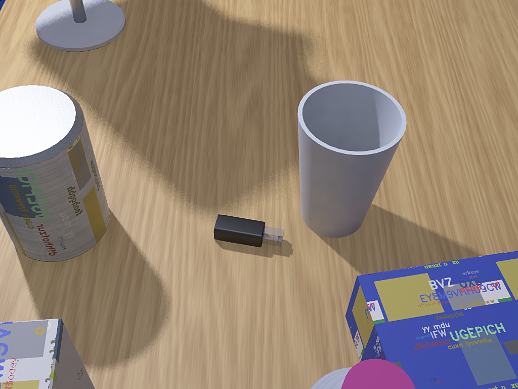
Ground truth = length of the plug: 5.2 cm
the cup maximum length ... 11.5 cm
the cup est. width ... 6.5 cm
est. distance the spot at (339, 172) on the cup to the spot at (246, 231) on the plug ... 9.2 cm
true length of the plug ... 5.2 cm
